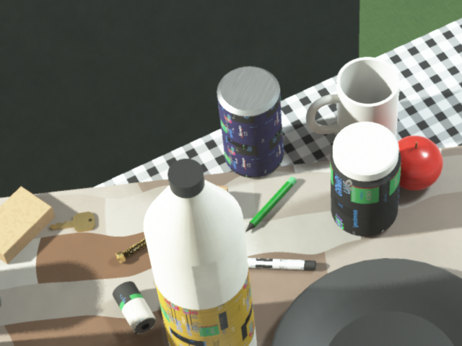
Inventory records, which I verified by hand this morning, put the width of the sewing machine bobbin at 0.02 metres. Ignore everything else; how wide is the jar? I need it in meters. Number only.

0.07

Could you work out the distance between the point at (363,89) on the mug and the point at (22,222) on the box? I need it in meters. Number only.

0.4

